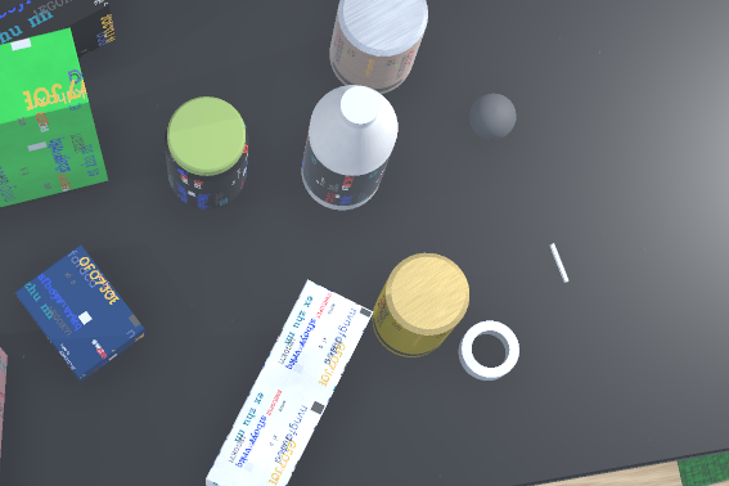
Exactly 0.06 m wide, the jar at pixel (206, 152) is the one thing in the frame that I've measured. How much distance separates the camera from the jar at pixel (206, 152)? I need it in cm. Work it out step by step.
Real size ≈ 6.0 cm (your figure)
Edge pixels: (166, 153), (247, 153)
Size in pixels = 247 - 166 = 81 px
Focal length ≈ 1640 px
Depth = focal length · real size / size in pixels = 1640 · 6.0 / 81 = 121.5 cm
